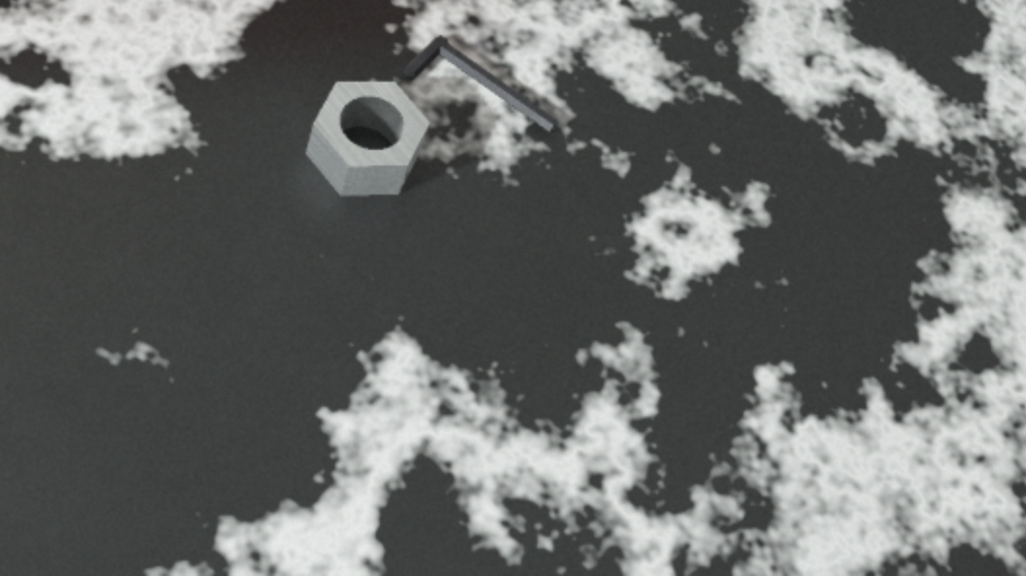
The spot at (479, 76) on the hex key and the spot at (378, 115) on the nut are 4.2 cm apart.
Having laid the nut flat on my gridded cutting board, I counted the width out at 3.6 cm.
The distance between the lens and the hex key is 74.5 cm.
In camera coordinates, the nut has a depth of 71.9 cm.
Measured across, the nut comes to 3.6 cm.
